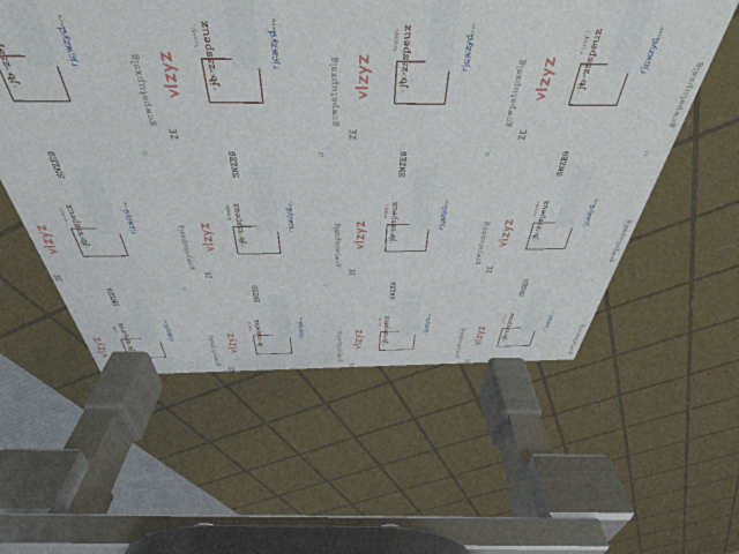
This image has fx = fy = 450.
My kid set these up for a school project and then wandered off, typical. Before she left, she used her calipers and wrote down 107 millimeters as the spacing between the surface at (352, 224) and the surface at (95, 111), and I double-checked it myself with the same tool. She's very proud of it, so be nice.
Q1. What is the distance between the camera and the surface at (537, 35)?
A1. The camera sees the surface at (537, 35) at a depth of 159 millimeters.

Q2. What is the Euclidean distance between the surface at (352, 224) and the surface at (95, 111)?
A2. The vector from the surface at (352, 224) to the surface at (95, 111) has a length of 107 millimeters.

